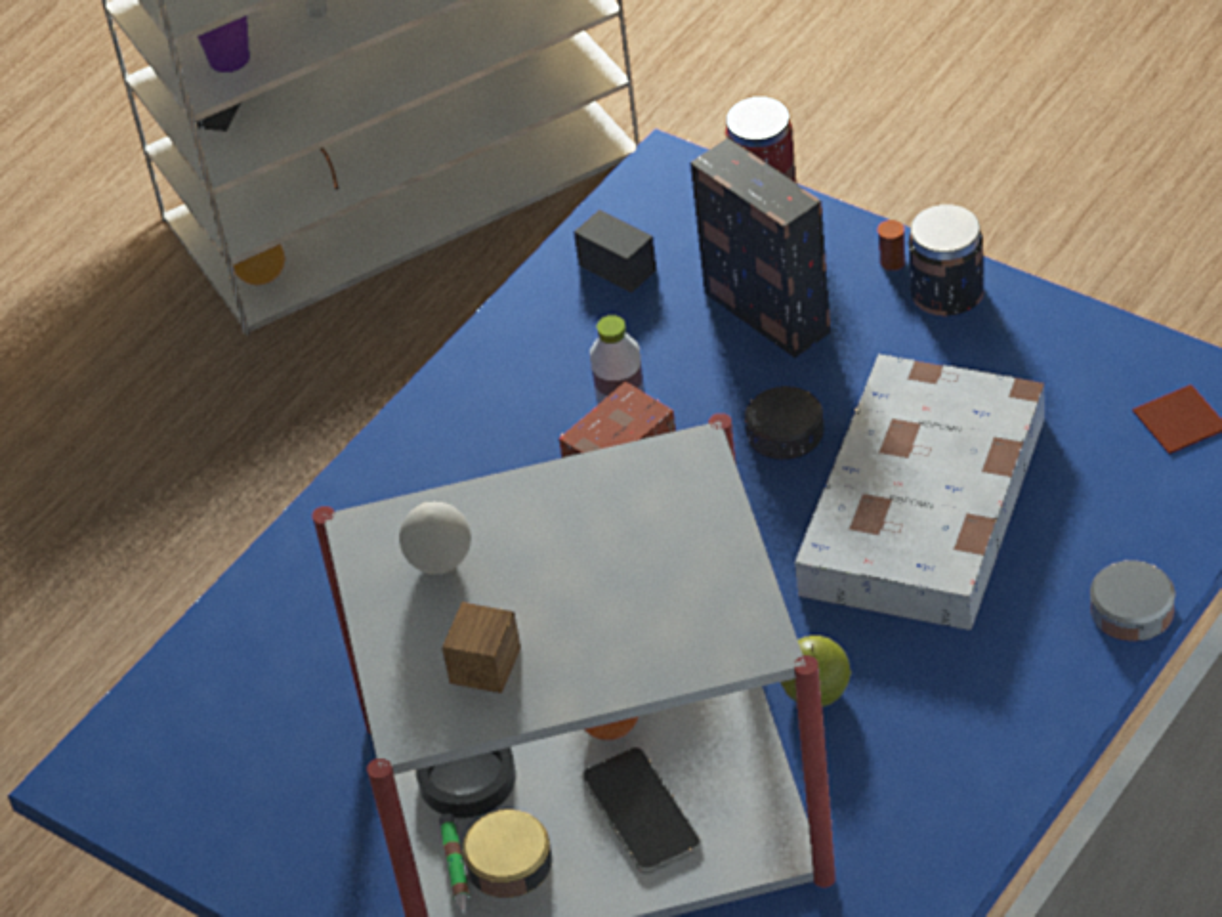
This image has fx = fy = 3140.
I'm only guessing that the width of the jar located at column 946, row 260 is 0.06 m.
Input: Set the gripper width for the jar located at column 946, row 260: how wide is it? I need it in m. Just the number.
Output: 0.08
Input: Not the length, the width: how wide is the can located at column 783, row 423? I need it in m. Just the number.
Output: 0.08
